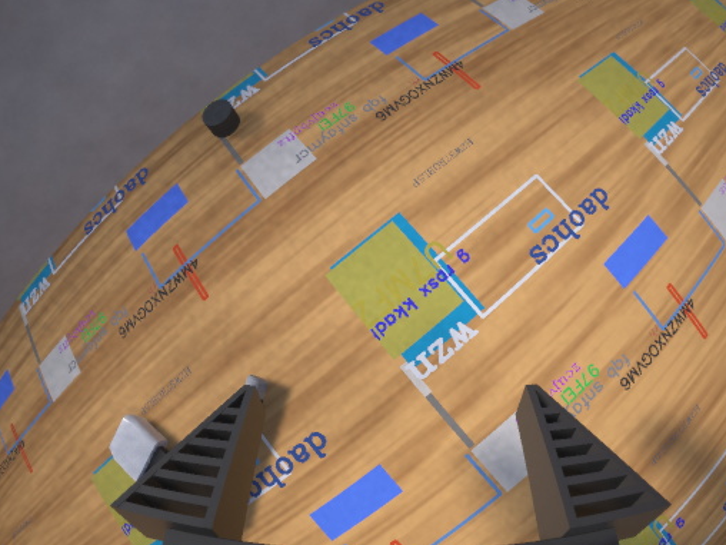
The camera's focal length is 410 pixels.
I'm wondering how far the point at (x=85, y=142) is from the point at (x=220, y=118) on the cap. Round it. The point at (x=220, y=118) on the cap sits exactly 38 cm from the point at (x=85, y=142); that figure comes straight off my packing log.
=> 38 cm
